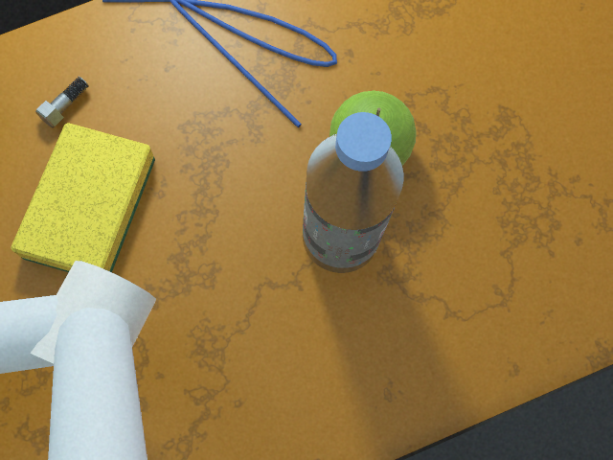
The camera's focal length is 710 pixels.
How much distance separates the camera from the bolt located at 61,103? It's roughly 57.1 cm from the lens.
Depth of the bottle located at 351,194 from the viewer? About 41.5 cm from the camera.
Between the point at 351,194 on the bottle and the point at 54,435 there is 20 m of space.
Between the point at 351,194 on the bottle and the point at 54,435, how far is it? That 20 m doesn't fit this picture. I'd estimate 20.5 cm.
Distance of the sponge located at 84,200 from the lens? It's roughly 53.3 cm from the lens.
